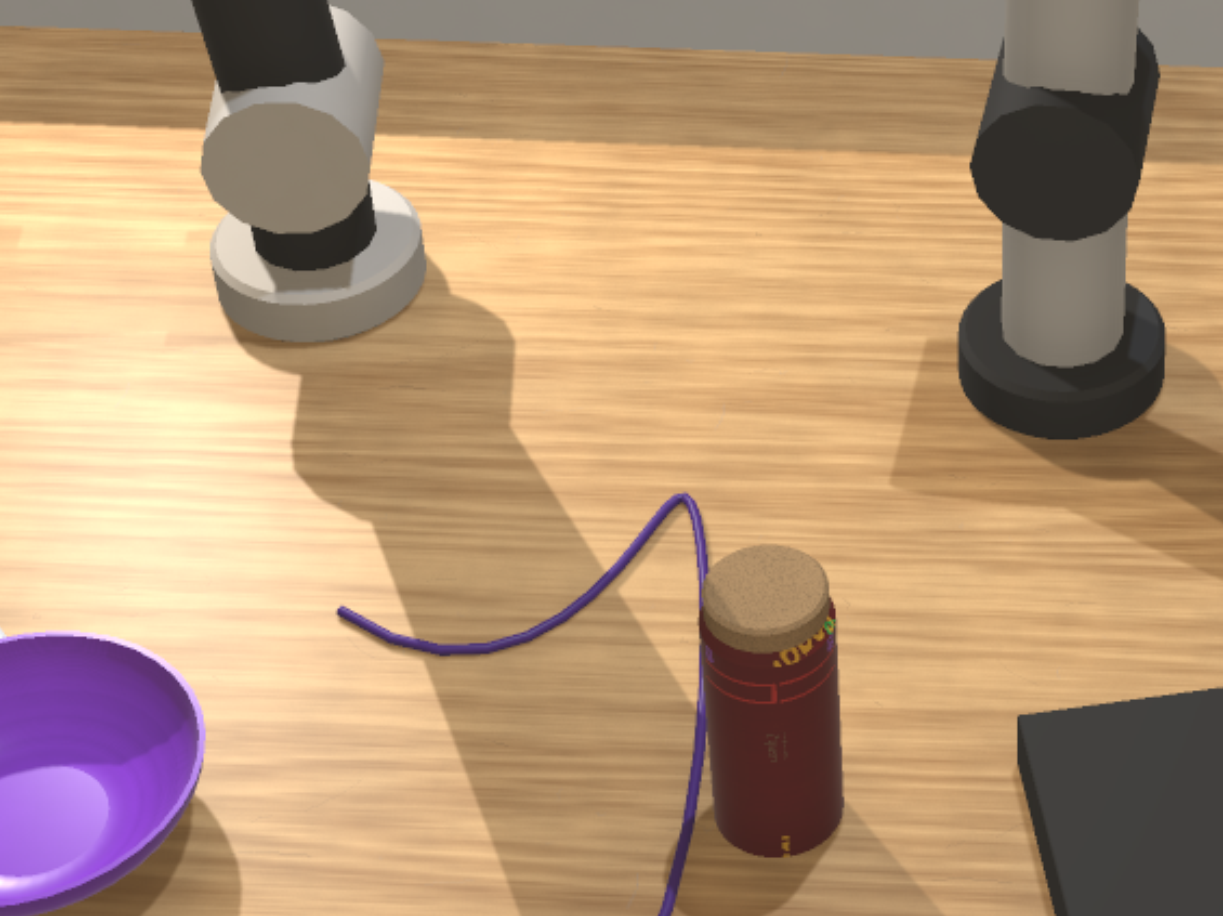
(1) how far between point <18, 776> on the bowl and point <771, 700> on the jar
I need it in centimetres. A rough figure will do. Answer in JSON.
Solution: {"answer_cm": 39}
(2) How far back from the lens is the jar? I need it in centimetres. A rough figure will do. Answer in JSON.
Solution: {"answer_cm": 138}
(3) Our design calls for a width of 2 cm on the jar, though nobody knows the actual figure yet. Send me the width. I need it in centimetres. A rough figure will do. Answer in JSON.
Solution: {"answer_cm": 6}
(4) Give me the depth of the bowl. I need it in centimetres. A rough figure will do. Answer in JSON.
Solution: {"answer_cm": 147}
